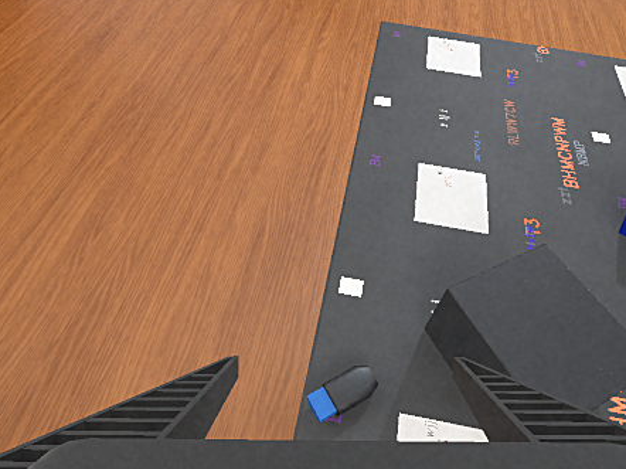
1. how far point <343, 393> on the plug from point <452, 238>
142 millimetres
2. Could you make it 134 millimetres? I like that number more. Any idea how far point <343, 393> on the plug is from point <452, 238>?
142 millimetres
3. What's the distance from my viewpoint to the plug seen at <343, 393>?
234 millimetres
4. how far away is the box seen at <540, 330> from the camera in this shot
216 millimetres
